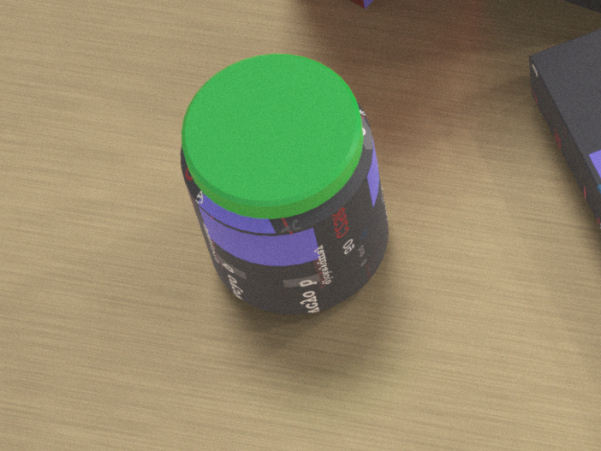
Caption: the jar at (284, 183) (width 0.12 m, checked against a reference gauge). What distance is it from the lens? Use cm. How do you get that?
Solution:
Real size = 12.0 cm (your figure)
Edge pixels: (193, 206), (376, 161)
Apparent size = sqrt((376 - 193)^2 + (206 - 161)^2) = 188 px
Focal length ≈ 2220 px
Distance = focal length * real size / apparent size = 2220 * 12.0 / 188 = 141.7 cm
